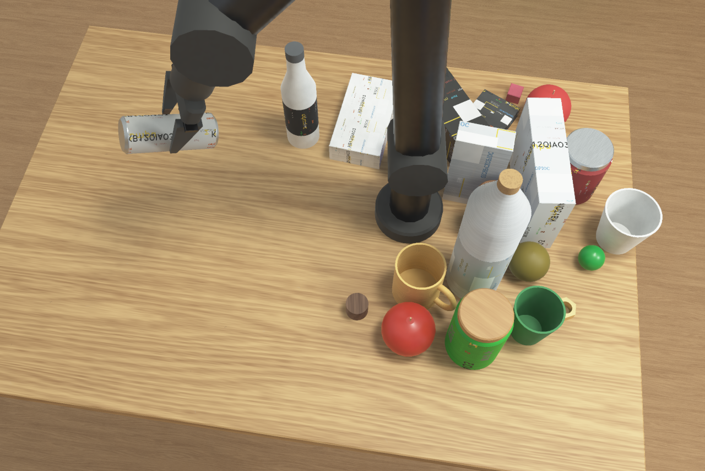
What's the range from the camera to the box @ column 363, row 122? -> 123.6 centimetres
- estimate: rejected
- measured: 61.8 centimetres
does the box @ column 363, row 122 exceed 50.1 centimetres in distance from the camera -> yep
